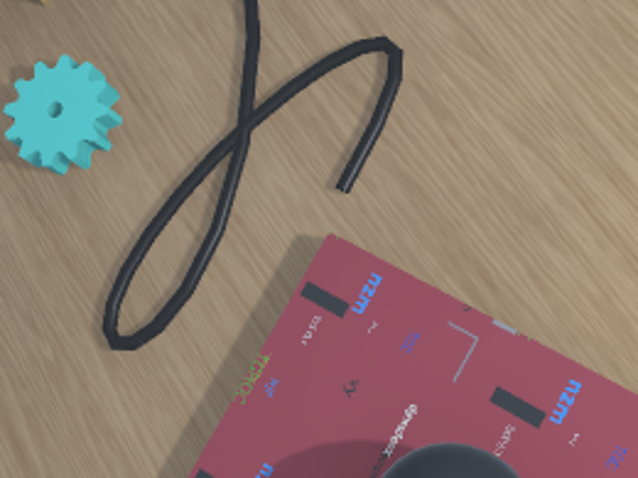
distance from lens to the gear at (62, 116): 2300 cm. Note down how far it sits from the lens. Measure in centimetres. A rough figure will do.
It looks closer to 47 cm, so I'd double-check that 2300 cm.
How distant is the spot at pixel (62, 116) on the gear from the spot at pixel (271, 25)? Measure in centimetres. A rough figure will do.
10 cm
